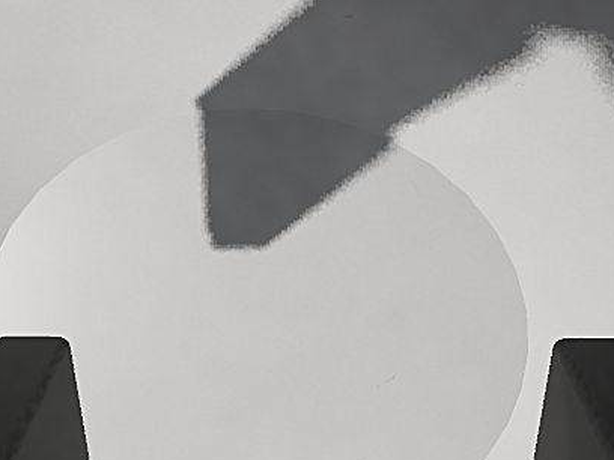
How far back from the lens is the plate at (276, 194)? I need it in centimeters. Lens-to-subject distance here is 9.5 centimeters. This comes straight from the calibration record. 9.5
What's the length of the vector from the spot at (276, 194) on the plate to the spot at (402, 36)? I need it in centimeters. 2.7
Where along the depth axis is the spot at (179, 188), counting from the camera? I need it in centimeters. 9.4
